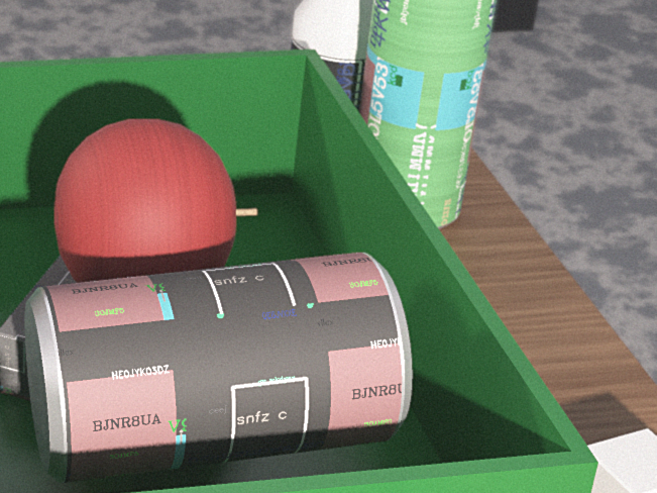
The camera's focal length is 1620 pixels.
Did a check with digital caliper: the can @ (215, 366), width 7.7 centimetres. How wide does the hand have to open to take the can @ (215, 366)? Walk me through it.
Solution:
Real size ≈ 7.7 cm (from the question)
So the width is 7.7 cm.
